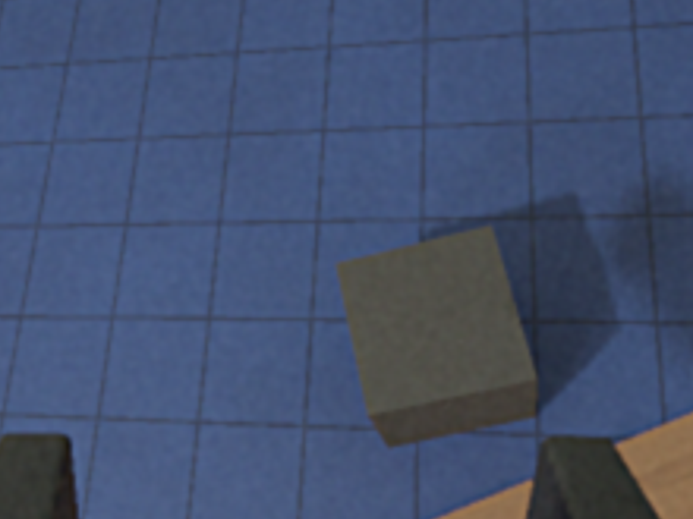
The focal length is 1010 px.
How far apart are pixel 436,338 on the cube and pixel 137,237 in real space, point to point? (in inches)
5 inches

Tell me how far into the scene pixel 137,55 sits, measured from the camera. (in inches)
14.8 inches

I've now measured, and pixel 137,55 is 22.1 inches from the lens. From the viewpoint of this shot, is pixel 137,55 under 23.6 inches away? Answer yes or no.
Yes

